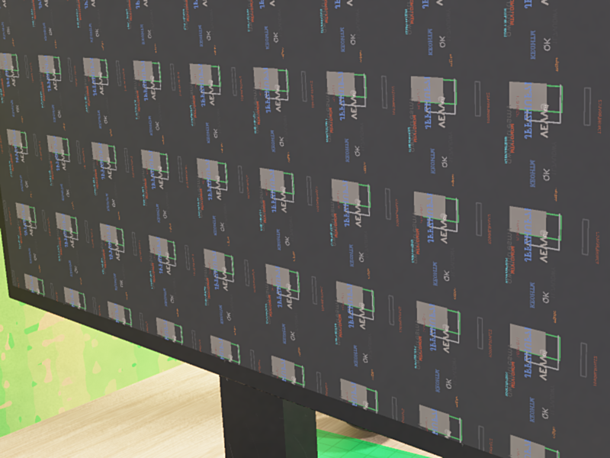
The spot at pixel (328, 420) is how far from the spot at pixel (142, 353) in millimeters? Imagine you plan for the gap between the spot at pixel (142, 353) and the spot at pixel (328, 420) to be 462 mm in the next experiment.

254 mm

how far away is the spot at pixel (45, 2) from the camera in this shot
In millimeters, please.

668 mm

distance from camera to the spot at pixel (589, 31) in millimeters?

404 mm

